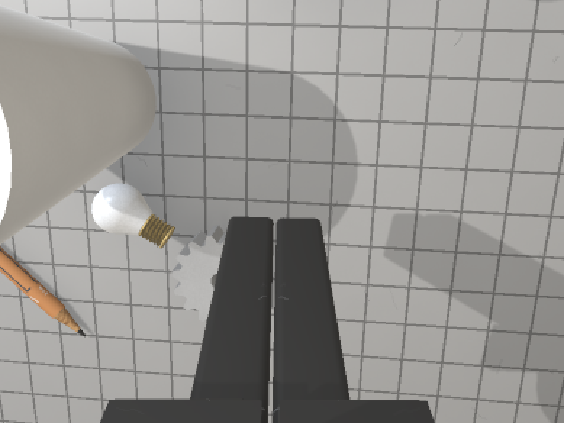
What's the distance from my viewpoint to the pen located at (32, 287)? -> approx. 23.2 cm
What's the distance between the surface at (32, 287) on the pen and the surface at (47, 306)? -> approx. 1.2 cm
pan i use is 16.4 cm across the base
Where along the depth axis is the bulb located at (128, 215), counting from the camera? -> approx. 19.9 cm
